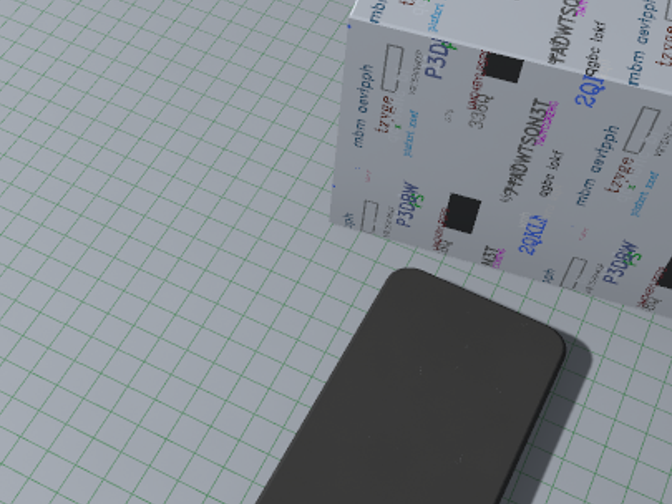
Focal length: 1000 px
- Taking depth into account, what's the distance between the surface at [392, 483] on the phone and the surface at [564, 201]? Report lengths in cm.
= 11.4
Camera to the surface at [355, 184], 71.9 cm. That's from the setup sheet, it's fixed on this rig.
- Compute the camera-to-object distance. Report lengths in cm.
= 71.9
